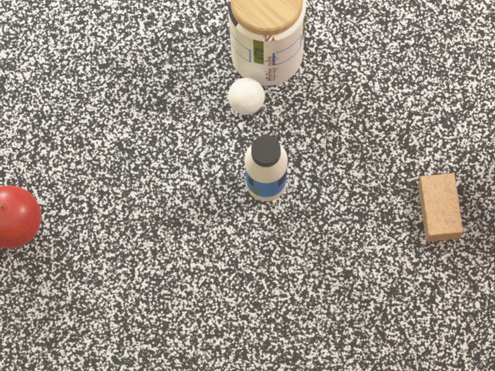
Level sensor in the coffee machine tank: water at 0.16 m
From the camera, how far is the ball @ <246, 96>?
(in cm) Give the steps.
Physical size ≈ 3.8 cm
Opposite edges: (228, 96), (264, 96)
Size in the image = 264 - 228 = 36 px
Focal length ≈ 1270 px
Distance = focal length * physical size / size in the image = 1270 * 3.8 / 36 = 134.1 cm
